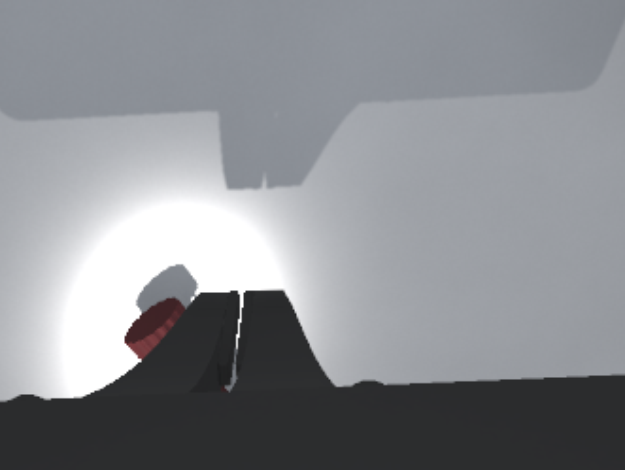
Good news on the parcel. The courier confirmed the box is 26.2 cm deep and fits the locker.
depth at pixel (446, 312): 15.2 cm
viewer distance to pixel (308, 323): 15.1 cm
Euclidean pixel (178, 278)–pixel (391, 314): 5 cm
